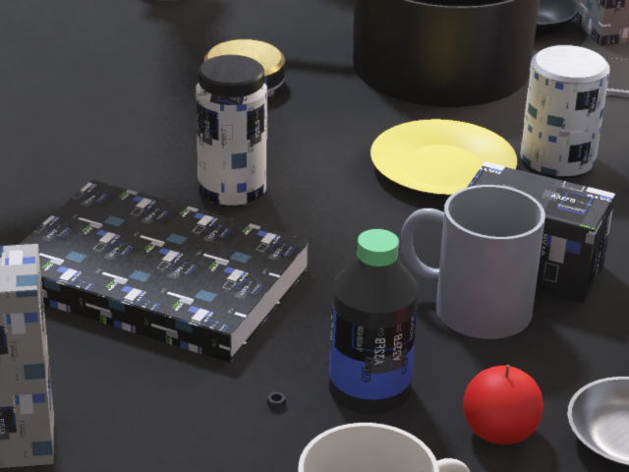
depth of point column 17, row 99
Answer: Roughly 156.4 cm.
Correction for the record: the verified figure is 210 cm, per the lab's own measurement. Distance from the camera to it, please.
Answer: Depth: 210 cm.
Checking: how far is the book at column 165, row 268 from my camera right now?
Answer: It's 170.1 cm away.
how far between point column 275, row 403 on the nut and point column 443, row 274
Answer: Straight line: 25.1 cm.
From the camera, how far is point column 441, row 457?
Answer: The depth is 150.6 cm.
